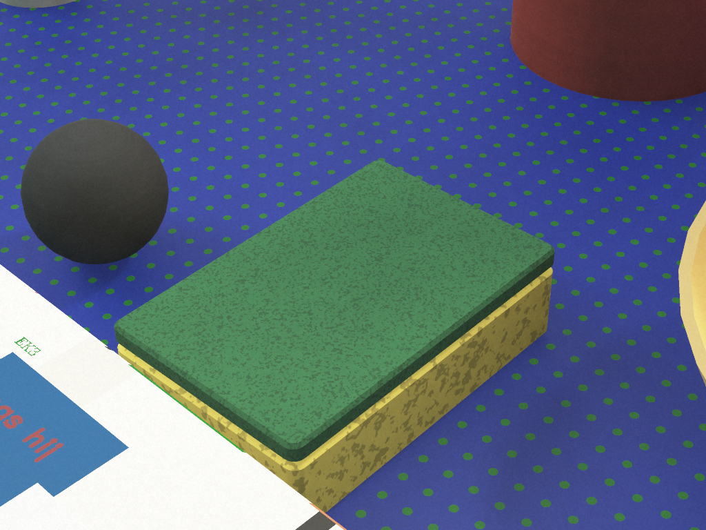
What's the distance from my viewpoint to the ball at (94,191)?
approx. 377 mm
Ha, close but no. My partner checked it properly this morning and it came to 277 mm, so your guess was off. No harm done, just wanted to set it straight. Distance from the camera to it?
277 mm
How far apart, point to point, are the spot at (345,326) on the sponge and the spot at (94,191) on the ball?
approx. 66 mm
